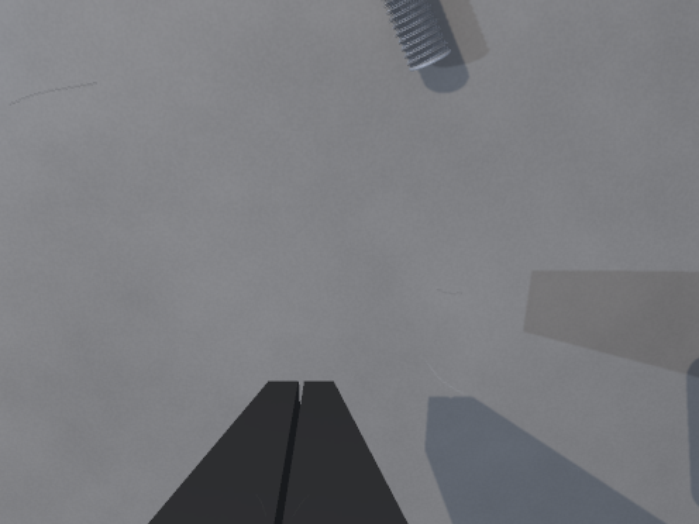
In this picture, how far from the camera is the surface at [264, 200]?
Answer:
Roughly 17.3 centimetres from the viewpoint.
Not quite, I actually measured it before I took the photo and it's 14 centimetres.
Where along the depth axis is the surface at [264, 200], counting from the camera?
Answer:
The depth is 14 centimetres.
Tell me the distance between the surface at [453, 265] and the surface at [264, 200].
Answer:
I get 4 centimetres.
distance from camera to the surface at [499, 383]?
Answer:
Depth: 15.4 centimetres.
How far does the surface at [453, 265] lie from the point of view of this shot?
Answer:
The camera is 14.4 centimetres from the surface at [453, 265].
